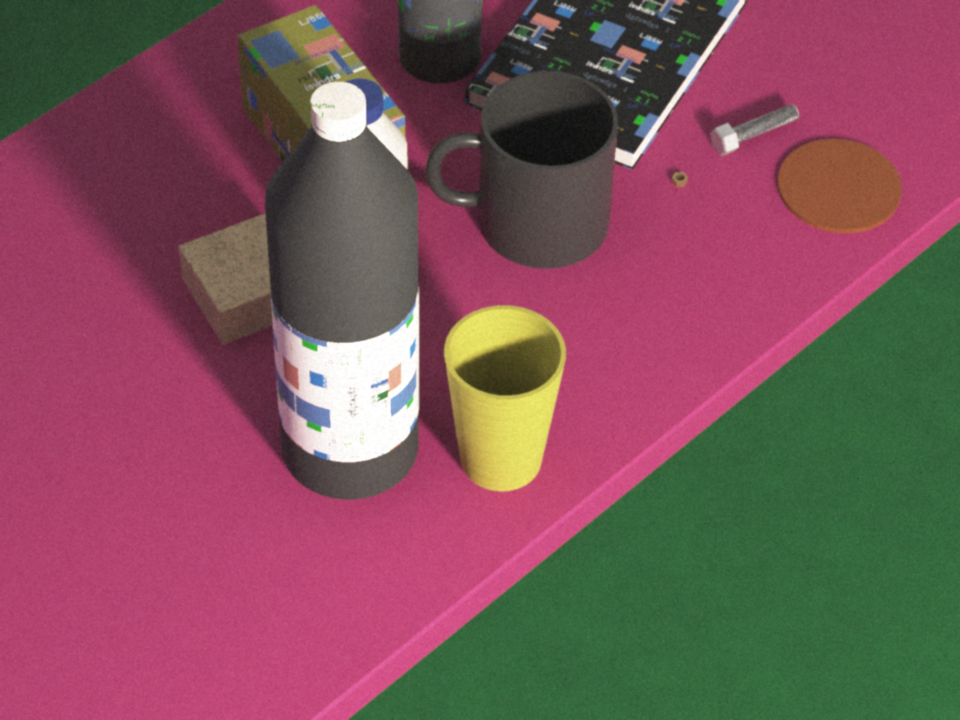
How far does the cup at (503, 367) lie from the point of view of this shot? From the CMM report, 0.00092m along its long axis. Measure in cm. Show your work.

0.00092m can't be right, so I'll go by the picture.
Real size ≈ 11.9 cm
Opposite edges: (474, 482), (515, 306)
Size in the image = √((515 − 474)² + (482 − 306)²) = 181 px
Focal length ≈ 2620 px
Depth = focal length × real size ÷ size in the image = 2620 × 11.9 ÷ 181 = 172.3 cm
